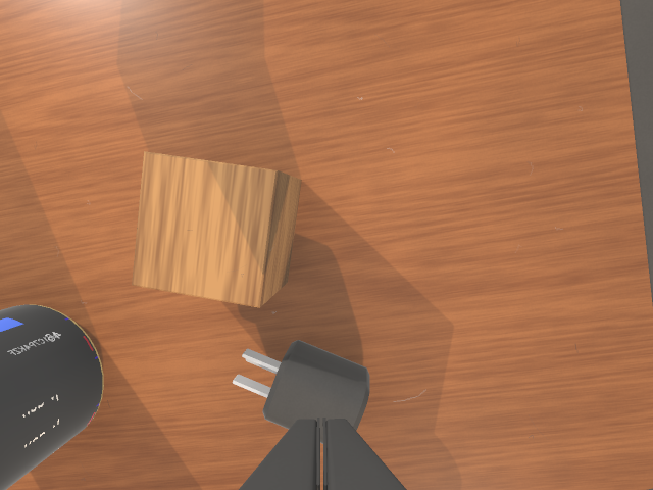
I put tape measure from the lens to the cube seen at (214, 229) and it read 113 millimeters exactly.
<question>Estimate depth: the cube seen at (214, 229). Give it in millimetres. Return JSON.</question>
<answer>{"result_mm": 113}</answer>
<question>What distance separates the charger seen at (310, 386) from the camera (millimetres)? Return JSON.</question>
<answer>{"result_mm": 129}</answer>
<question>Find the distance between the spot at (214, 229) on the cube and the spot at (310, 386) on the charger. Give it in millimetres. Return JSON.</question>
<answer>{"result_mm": 60}</answer>
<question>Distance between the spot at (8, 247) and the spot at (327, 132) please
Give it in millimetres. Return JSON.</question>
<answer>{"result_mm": 143}</answer>
